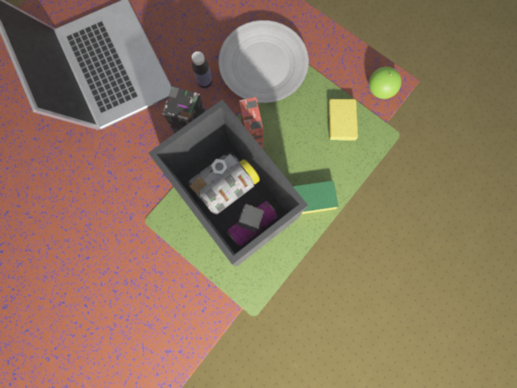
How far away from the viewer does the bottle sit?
1009 mm.

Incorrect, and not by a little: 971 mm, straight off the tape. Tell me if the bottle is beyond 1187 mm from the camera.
No.

